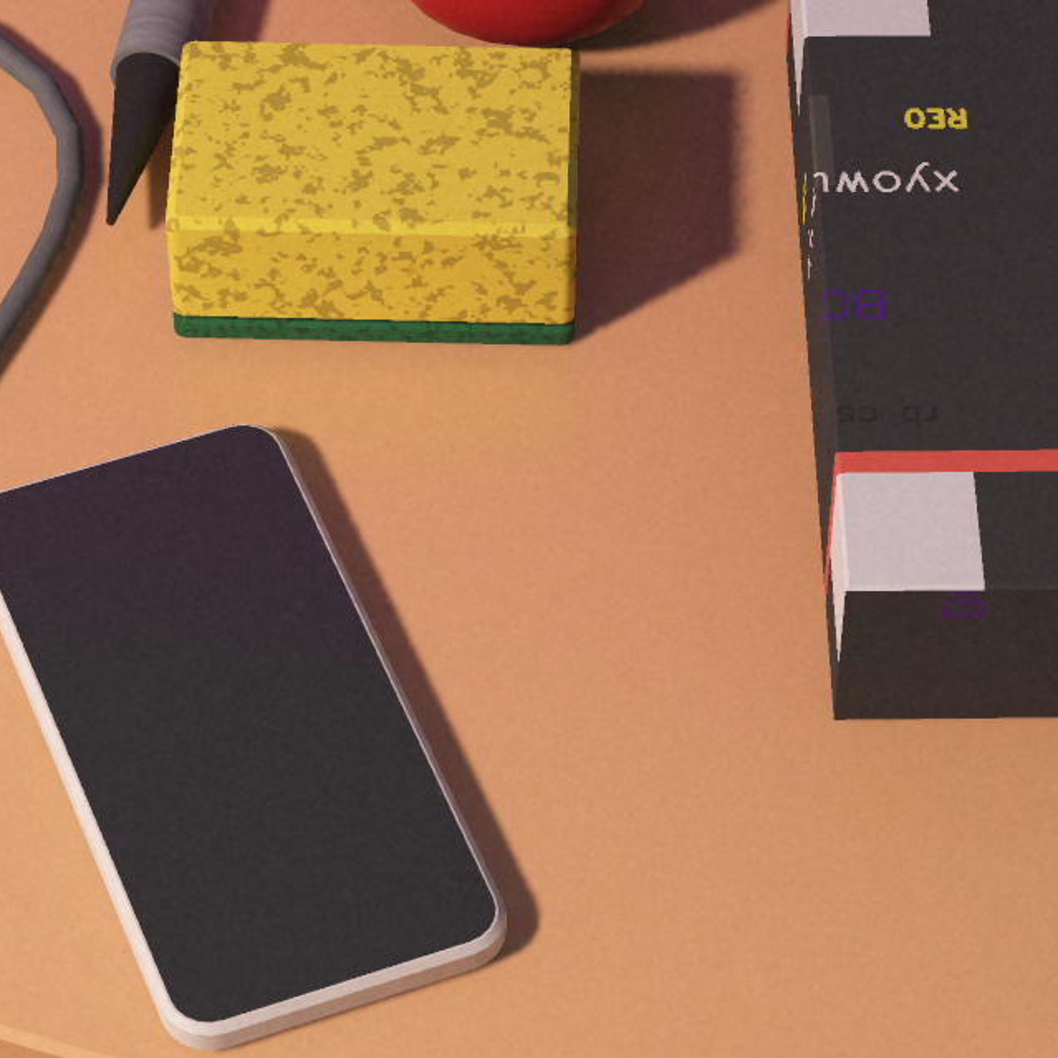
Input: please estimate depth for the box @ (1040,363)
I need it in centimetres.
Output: roughly 97.2 centimeters
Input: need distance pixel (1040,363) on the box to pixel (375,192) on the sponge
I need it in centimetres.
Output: roughly 14.6 centimeters
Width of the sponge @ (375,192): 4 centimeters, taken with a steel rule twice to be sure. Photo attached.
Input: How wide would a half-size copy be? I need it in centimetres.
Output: 2 centimeters
